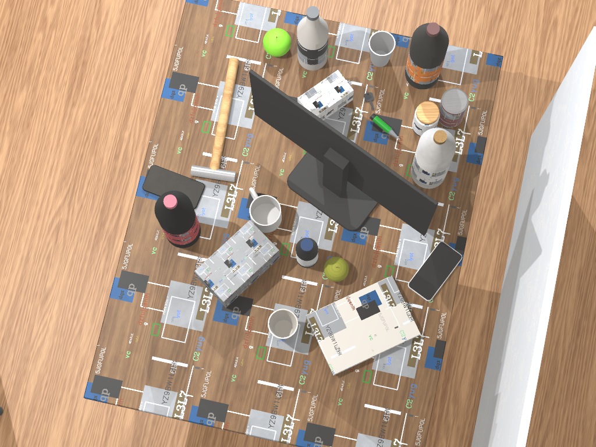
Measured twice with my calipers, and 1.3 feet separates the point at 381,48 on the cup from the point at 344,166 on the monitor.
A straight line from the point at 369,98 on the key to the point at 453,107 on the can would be 0.7 feet long.
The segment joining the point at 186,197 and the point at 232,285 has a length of 0.7 feet.
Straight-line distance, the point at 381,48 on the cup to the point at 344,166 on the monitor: 1.3 feet.
